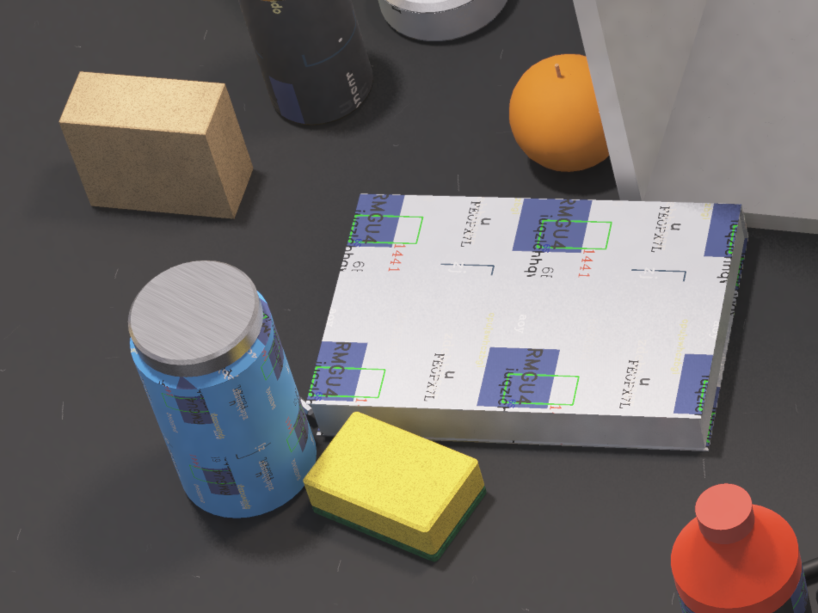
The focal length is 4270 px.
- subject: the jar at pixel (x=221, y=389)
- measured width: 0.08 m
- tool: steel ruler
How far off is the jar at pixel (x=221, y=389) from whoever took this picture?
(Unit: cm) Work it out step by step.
Real size = 8.0 cm (from the question)
Edges: (154, 412), (288, 365)
Size in the image = √((288 − 154)² + (412 − 365)²) = 142 px
Depth = focal length × real size ÷ size in the image = 4270 × 8.0 ÷ 142 = 240.6 cm
